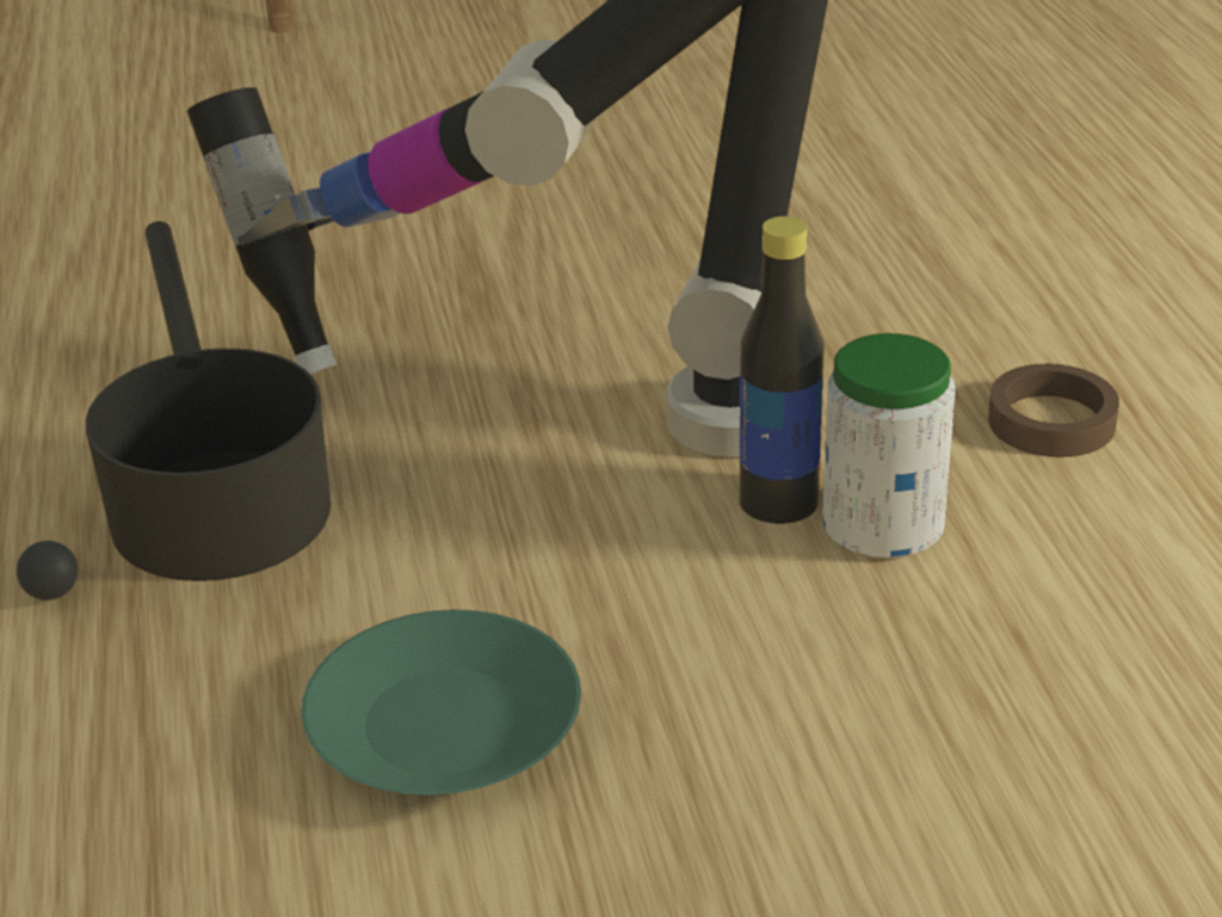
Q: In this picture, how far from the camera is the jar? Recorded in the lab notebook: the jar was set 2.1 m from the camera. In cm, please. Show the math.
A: Distance = 210.0 cm (your figure)
Answer: 210.0 cm
